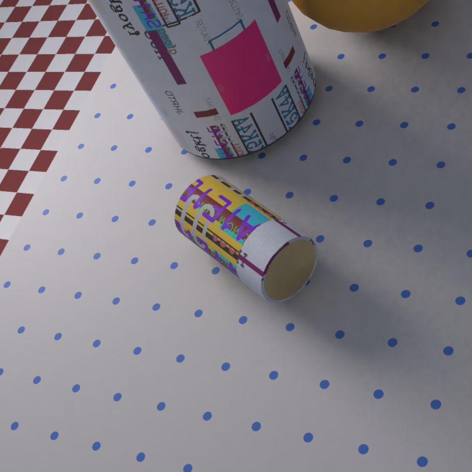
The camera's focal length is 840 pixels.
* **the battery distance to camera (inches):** 11.2
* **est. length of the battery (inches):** 2.2
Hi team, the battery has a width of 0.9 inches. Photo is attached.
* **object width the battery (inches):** 0.9
